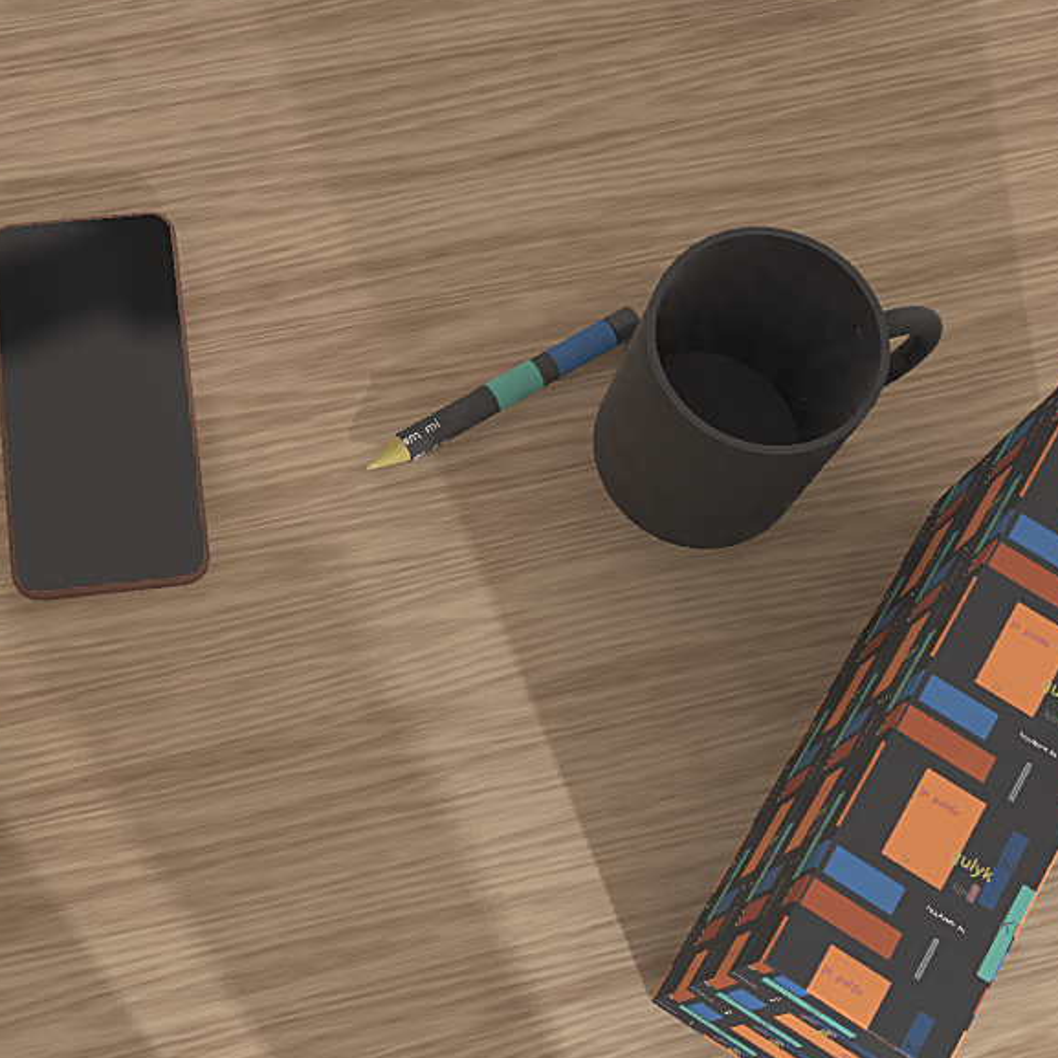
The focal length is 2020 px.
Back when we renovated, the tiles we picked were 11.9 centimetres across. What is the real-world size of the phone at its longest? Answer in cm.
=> About 15.1 centimetres.
